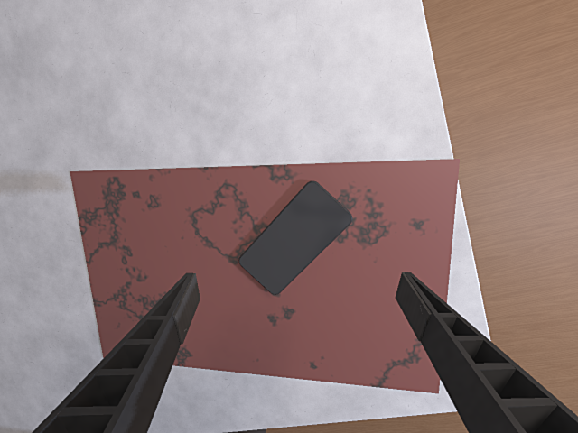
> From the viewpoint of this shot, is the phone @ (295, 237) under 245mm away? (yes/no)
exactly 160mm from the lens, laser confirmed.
yes
